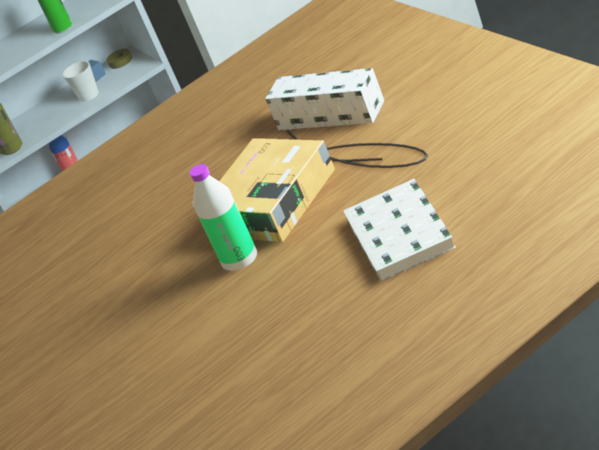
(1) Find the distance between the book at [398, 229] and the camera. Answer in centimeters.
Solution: Roughly 238 cm from the viewpoint.
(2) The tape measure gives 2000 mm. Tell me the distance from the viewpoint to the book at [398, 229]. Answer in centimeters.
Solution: 200 cm from the camera.
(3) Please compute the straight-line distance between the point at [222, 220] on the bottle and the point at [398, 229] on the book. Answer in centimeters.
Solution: I get 25 cm.
